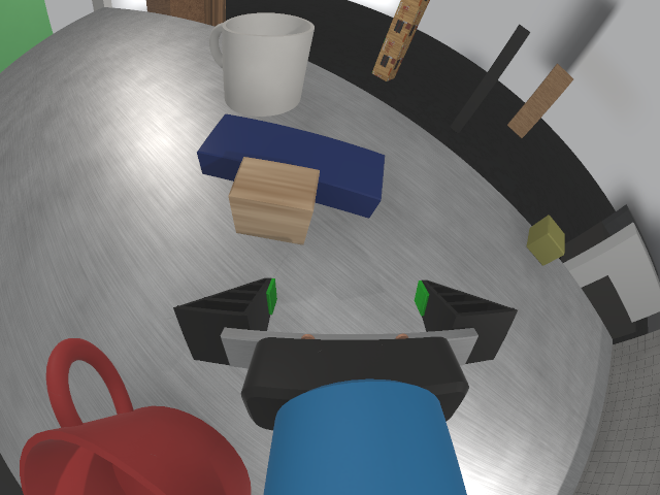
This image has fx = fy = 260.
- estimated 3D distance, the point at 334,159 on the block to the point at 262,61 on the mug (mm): 98
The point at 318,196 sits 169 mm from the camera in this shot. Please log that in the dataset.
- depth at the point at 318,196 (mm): 169
